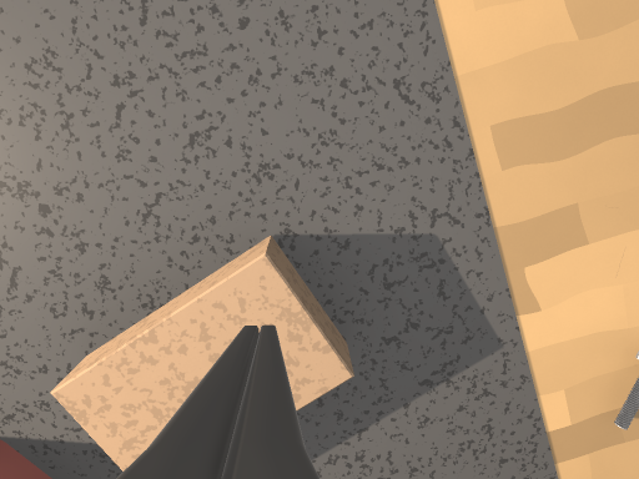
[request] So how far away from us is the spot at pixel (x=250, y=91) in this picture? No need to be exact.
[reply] 17 centimetres
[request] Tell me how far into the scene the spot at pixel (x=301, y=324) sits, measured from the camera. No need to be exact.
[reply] 16 centimetres
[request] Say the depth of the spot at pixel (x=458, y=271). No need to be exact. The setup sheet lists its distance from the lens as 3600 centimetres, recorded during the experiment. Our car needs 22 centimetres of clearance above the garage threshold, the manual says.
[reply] 3600 centimetres can't be right. It looks like about 19 centimetres.
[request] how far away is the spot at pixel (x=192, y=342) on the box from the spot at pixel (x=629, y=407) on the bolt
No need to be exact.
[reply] 20 centimetres
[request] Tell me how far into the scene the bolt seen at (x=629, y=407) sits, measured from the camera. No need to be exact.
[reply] 20 centimetres
